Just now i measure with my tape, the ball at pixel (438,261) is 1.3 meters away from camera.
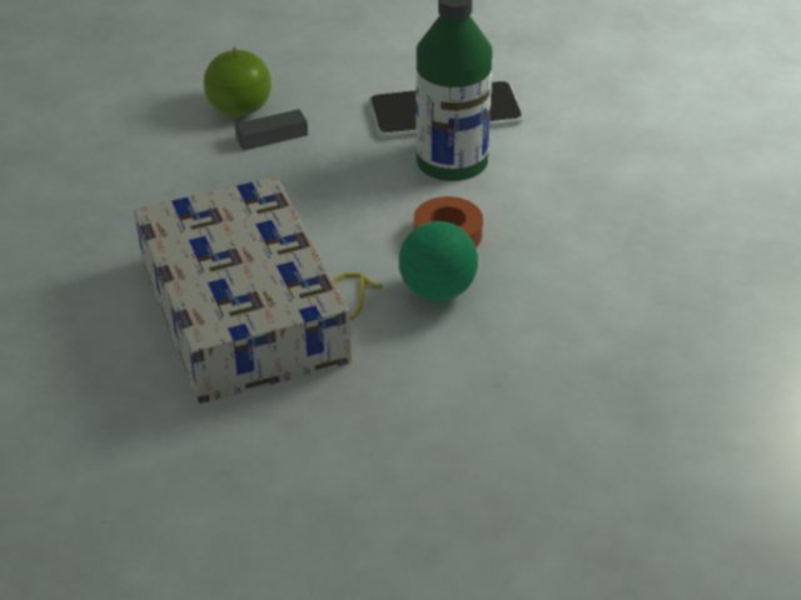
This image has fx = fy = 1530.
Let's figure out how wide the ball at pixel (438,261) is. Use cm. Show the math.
Distance ≈ 130.0 cm (from the question)
Edges: (398, 261), (477, 261)
Apparent size = 477 − 398 = 79 px
Real size = distance × apparent size / focal length = 130.0 × 79 / 1530 = 6.7 cm
